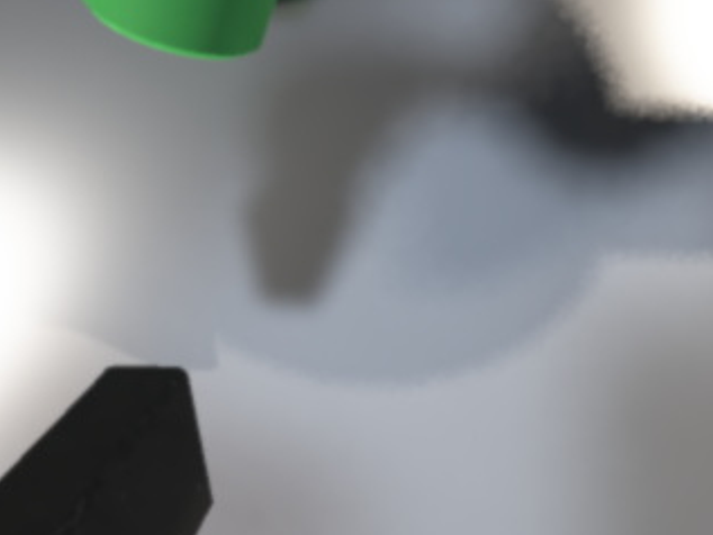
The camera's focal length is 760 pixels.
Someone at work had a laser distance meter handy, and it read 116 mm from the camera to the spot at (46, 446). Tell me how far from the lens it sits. 116 mm
